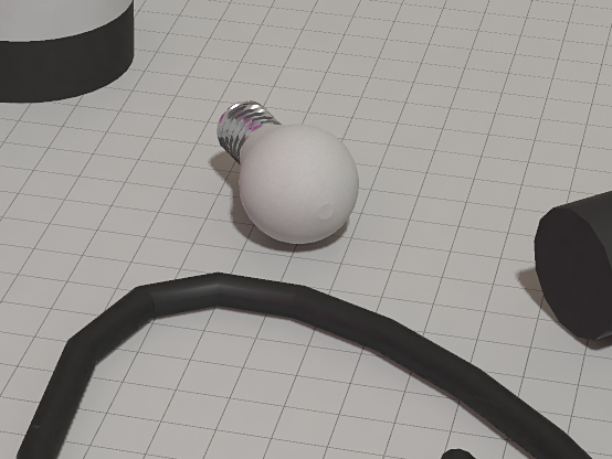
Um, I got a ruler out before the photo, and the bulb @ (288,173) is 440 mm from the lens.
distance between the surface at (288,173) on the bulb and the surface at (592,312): 63 mm
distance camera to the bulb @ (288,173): 440 mm
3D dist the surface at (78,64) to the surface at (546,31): 110 mm
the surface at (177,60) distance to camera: 521 mm
